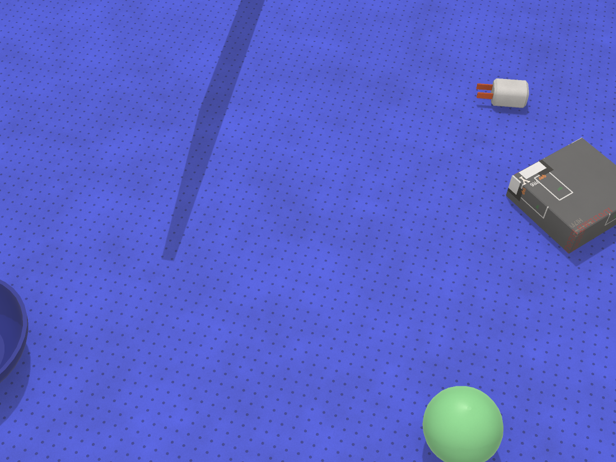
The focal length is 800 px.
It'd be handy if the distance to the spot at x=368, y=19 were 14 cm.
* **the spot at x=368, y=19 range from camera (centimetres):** 86.5
